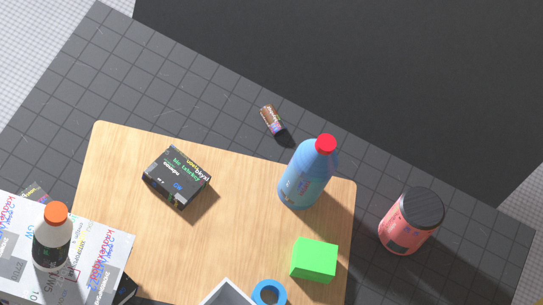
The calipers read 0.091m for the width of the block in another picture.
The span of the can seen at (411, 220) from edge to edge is 0.07m.
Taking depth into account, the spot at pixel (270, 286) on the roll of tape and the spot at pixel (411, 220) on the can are 0.24m apart.
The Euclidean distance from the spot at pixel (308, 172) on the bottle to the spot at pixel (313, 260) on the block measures 0.14m.
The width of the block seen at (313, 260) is 0.07m.
